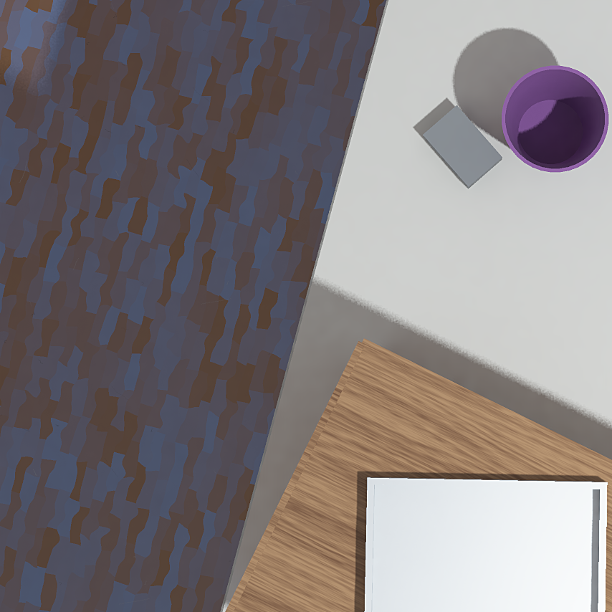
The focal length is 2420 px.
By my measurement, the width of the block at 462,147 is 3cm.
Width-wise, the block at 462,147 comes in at 3cm.
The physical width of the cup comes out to 7cm.
